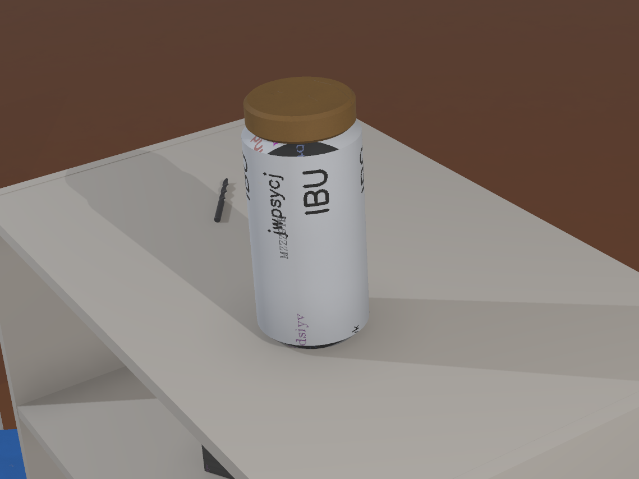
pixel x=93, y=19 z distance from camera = 4.743 m
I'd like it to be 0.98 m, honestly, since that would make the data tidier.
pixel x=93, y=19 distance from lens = 4.743 m
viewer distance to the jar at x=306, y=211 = 0.681 m
